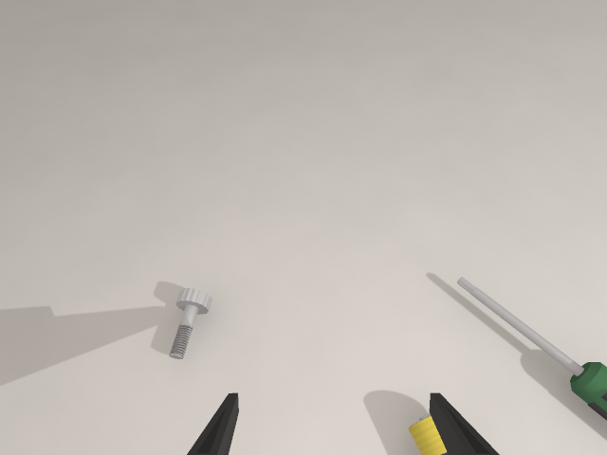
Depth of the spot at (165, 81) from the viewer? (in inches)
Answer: around 14.6 inches
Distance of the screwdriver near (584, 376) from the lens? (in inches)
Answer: around 6.9 inches
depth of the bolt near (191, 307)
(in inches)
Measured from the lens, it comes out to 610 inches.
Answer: It looks closer to 8.1 inches, so I'd double-check that 610 inches.
